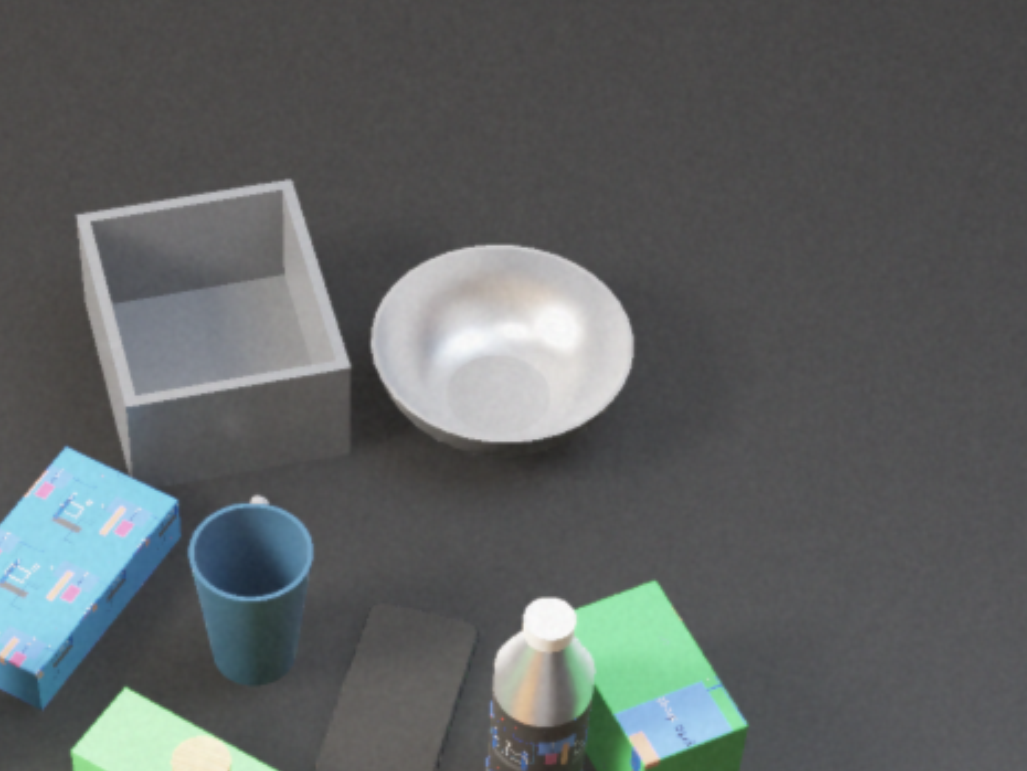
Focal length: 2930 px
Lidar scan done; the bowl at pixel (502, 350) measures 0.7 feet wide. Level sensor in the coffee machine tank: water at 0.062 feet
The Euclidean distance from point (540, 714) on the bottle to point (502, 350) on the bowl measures 1.6 feet.
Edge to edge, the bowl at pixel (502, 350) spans 0.7 feet.
